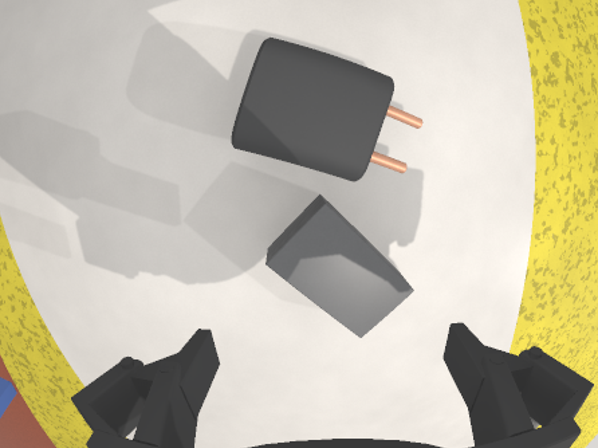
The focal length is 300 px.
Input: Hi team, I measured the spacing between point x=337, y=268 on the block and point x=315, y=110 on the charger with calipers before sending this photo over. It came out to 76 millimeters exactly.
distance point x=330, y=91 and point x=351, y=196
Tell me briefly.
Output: Going straight from point x=330, y=91 to point x=351, y=196 covers 63 millimeters.
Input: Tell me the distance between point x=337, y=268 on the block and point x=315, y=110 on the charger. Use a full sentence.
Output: A string stretched from point x=337, y=268 on the block to point x=315, y=110 on the charger would measure 76 millimeters.
